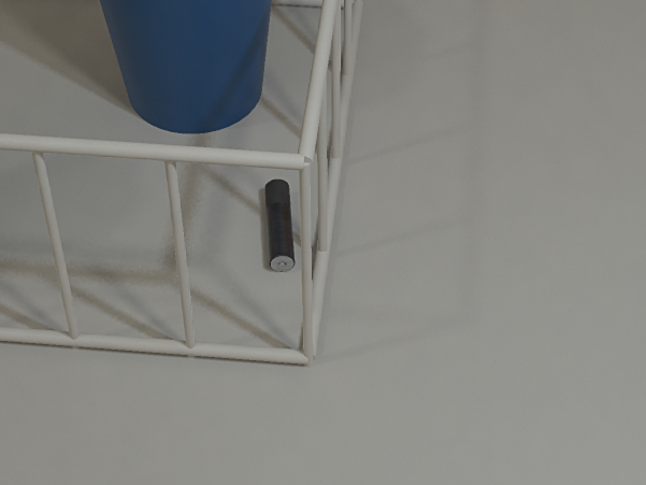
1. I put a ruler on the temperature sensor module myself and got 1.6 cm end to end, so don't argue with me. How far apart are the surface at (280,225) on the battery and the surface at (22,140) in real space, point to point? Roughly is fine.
14 cm
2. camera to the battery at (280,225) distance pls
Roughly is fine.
61 cm
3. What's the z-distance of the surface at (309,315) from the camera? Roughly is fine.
55 cm
